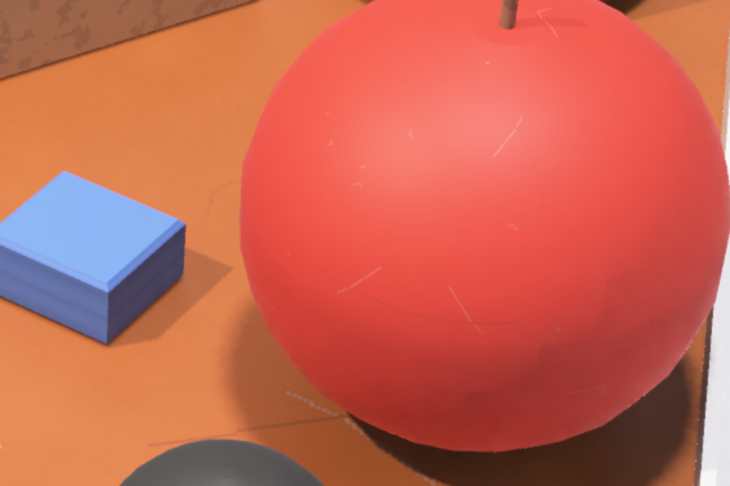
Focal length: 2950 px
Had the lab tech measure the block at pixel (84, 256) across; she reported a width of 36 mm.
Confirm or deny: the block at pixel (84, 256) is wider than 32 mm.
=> Yep.
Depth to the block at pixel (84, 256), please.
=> 601 mm.
